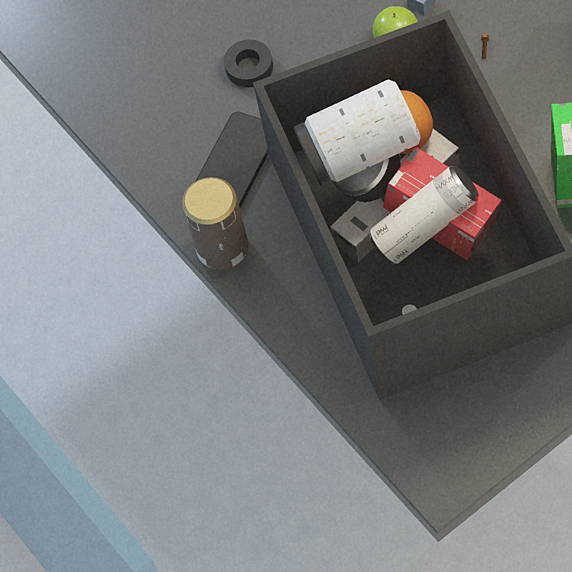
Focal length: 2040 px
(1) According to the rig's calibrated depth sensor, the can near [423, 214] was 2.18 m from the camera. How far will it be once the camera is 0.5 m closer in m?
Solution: 1.68 m.
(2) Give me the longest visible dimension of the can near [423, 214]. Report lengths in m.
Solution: 0.13 m.
